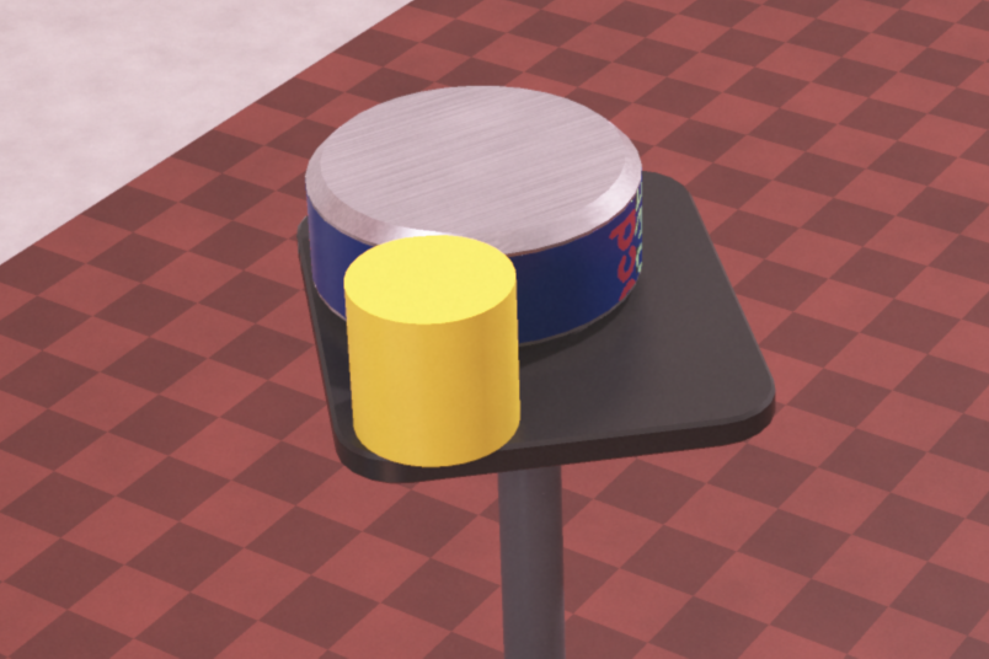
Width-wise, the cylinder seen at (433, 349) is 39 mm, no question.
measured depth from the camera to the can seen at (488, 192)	698 mm
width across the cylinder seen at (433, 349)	39 mm
